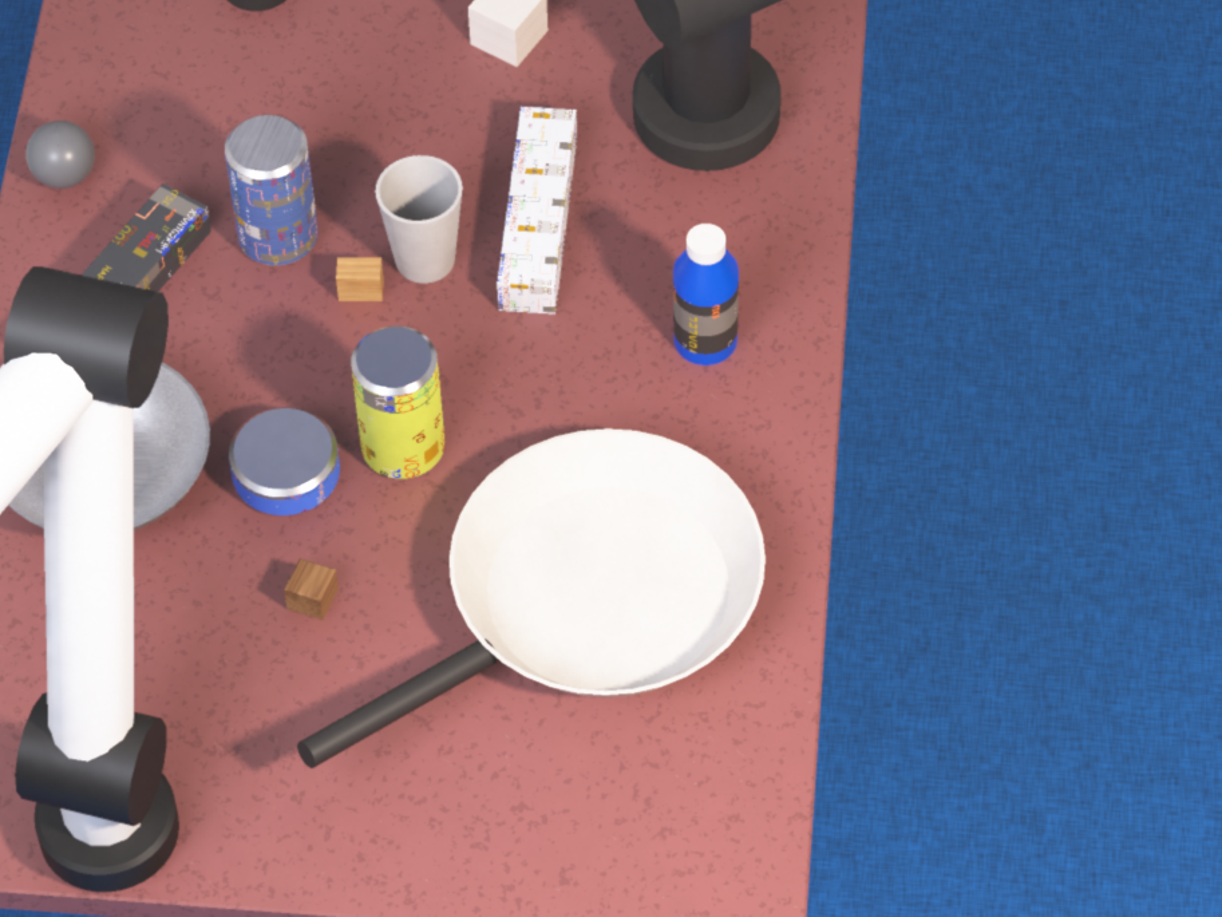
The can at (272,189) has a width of 0.2 ft.
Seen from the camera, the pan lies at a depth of 10 ft.
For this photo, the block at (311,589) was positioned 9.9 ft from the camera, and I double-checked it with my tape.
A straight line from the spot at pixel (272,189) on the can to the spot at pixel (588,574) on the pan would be 1.3 ft long.
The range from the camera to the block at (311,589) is 9.9 ft.
